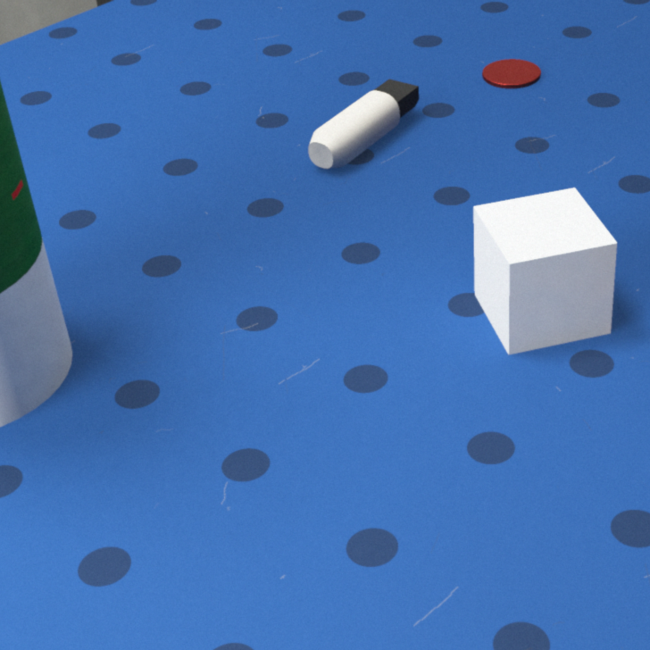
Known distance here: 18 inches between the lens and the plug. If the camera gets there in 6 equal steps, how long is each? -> 3 inches
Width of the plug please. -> 0.6 inches
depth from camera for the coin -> 20.1 inches
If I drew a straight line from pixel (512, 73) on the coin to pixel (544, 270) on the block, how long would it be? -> 7.3 inches
